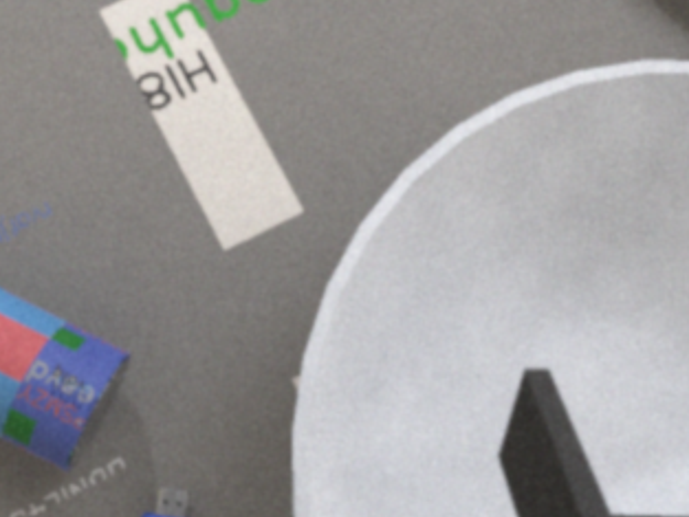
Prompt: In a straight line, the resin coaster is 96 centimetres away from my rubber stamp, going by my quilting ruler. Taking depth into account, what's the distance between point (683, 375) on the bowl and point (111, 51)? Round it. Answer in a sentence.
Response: As the crow flies, point (683, 375) on the bowl to point (111, 51) is 19 centimetres.

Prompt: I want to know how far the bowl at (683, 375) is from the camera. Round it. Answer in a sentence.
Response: The bowl at (683, 375) has a depth from the camera of 25 centimetres.

